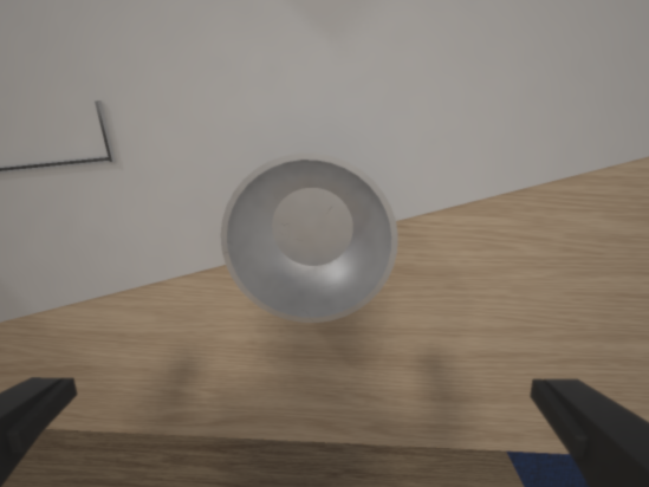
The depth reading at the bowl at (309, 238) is 22.3 cm.
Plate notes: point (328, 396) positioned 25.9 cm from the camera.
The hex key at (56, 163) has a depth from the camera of 21.6 cm.
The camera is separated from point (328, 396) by 25.9 cm.
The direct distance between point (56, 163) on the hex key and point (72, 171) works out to 0.8 cm.
